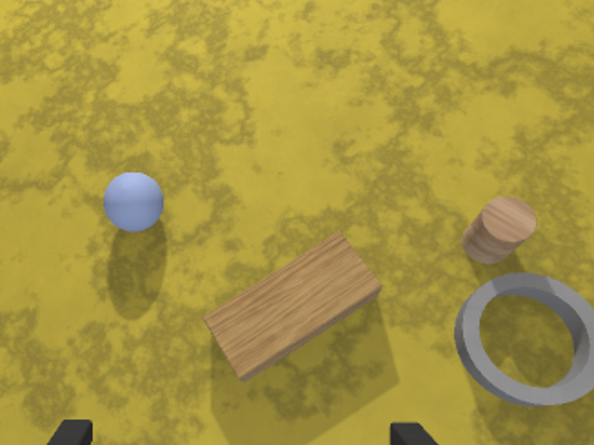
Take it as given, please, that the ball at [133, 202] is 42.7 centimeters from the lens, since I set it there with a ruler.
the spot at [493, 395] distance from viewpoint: 41.7 centimeters
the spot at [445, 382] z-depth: 42 centimeters
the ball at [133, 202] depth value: 42.7 centimeters
